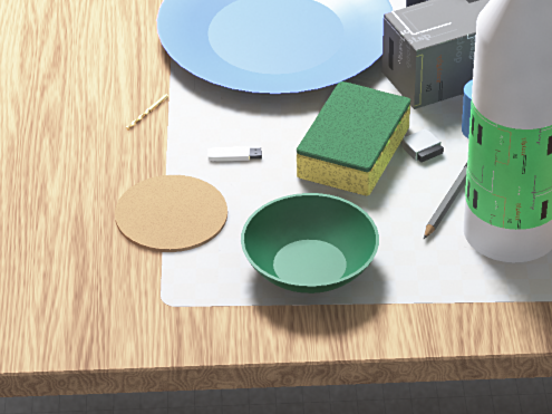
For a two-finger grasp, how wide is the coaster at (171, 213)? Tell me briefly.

Maybe 0.3 feet.

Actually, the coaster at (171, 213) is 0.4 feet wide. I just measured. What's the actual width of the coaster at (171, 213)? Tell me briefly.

Based on your figure, 0.4 feet.

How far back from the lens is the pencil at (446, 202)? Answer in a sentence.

The depth is 7.6 feet.

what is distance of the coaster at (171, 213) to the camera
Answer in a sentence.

It's 7.6 feet away.

